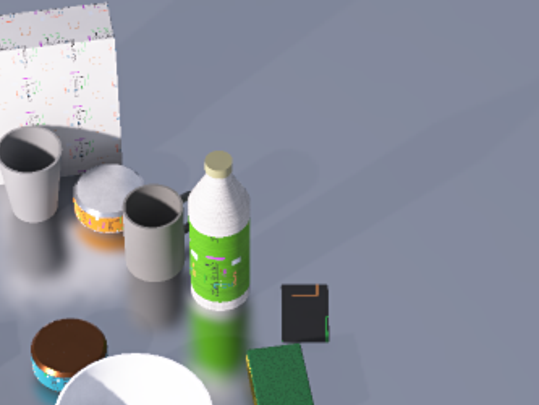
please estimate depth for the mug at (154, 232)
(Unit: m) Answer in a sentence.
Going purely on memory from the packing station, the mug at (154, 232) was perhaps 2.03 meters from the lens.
I'd say 2.66 meters.
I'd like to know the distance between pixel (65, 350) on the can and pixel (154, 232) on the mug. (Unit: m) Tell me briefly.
Just about 0.17 meters.
